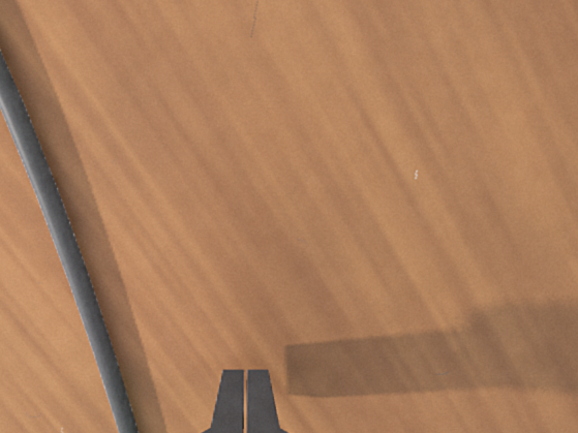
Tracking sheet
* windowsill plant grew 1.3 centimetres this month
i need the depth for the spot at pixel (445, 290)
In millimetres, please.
Approx. 160mm.
